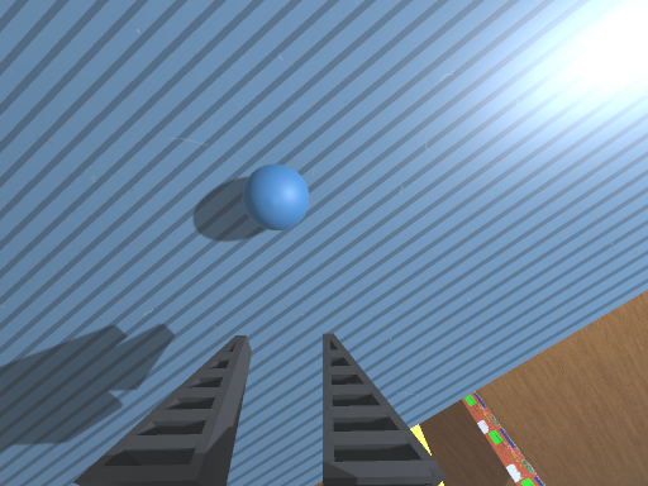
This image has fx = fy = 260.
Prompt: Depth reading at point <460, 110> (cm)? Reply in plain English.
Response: 17.7 centimetres, roughly.

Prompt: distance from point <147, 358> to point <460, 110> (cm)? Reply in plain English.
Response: ~31.7 centimetres

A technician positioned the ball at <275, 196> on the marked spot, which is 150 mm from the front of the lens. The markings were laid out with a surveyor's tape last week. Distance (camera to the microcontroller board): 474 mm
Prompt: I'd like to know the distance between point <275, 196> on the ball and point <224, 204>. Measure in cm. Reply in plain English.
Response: 6.3 centimetres

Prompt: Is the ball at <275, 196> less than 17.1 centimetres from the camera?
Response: Yes

